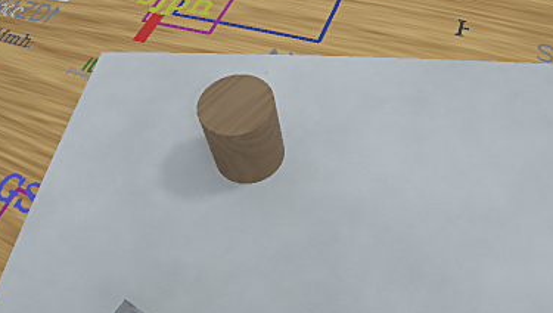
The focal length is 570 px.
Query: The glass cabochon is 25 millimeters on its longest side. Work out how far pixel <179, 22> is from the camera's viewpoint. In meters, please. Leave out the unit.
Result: 0.392
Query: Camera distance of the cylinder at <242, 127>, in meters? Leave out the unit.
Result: 0.274
